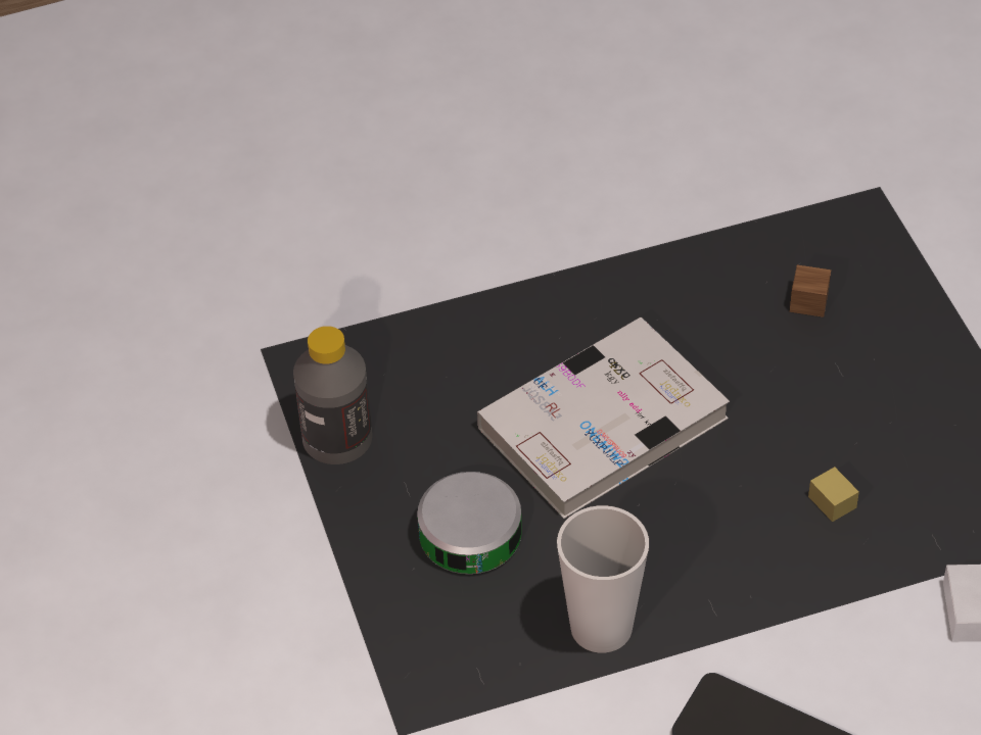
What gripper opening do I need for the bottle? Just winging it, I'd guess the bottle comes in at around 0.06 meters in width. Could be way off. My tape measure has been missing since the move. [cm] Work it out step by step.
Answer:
Distance from the camera ~ 197.7 cm
Endpoints: (296, 399), (367, 390)
Size in the image = sqrt((367 - 296)**2 + (399 - 390)**2) = 72 px
Focal length ~ 2390 px
Physical size = distance from the camera * size in the image / focal length = 197.7 * 72 / 2390 = 6.0 cm
